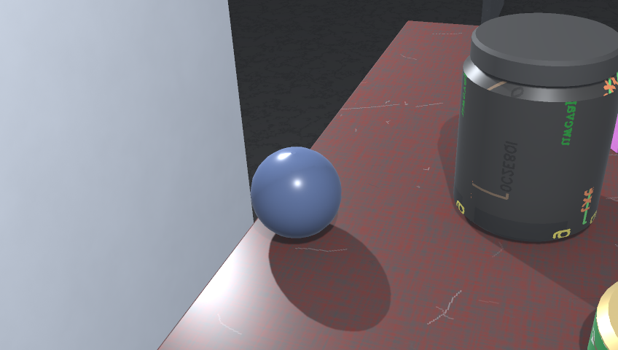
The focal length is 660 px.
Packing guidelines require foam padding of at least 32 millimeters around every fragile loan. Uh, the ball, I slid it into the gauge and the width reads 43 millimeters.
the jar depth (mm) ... 279
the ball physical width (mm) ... 43
